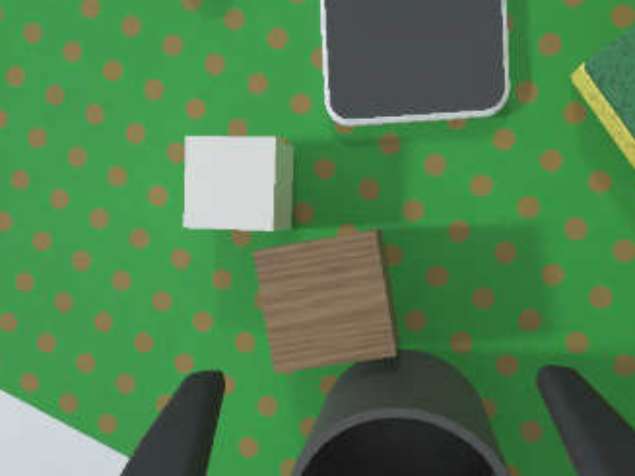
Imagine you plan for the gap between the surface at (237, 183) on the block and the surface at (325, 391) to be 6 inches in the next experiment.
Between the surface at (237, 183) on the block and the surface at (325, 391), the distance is 4 inches.
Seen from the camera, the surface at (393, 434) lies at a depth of 10 inches.
